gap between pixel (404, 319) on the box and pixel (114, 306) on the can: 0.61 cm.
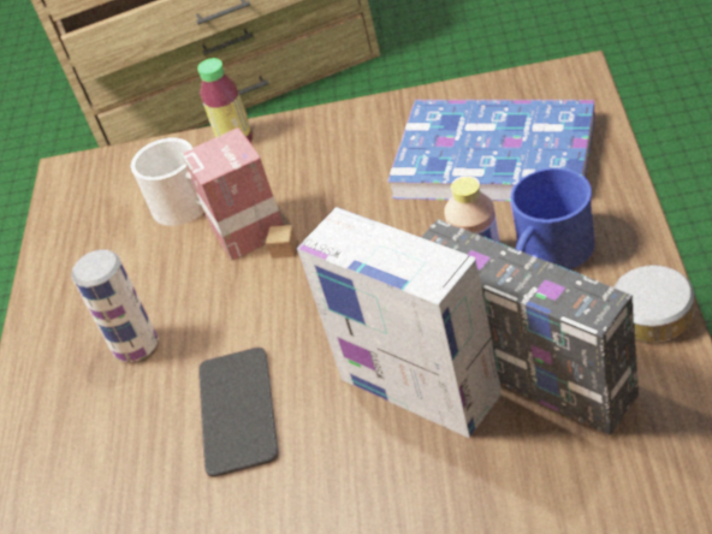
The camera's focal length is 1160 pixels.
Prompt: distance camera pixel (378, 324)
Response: 112.3 cm

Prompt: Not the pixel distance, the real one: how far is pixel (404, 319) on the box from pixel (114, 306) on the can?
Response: It looks closer to 35.8 cm, so I'd double-check that 0.61 cm.

